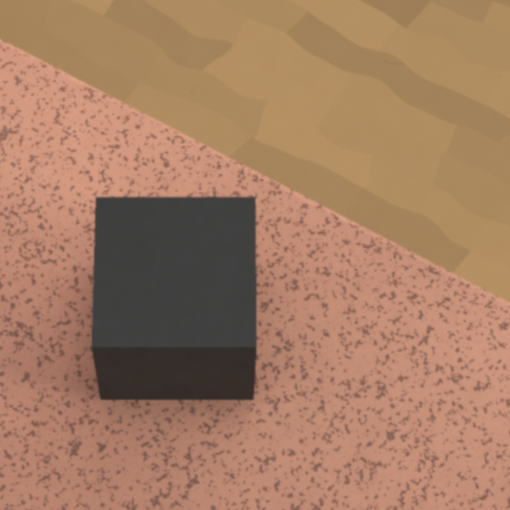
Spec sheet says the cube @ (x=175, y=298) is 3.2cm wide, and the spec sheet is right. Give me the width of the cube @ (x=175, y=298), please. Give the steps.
Physical size = 3.2 cm (from the question)
No estimate is needed, so the answer is 3.2 cm.
